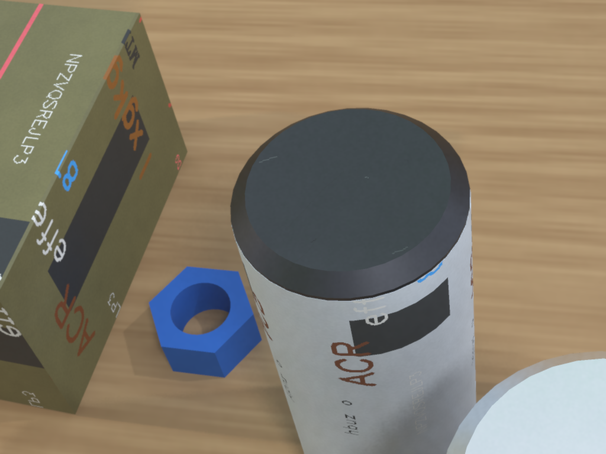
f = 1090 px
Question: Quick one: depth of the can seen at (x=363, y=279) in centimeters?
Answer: Somewhere near 22.4 centimeters.

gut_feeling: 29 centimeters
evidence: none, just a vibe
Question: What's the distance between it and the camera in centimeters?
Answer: 22.4 centimeters, roughly.

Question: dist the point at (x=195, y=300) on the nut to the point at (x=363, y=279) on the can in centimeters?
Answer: Somewhere around 16.3 centimeters.

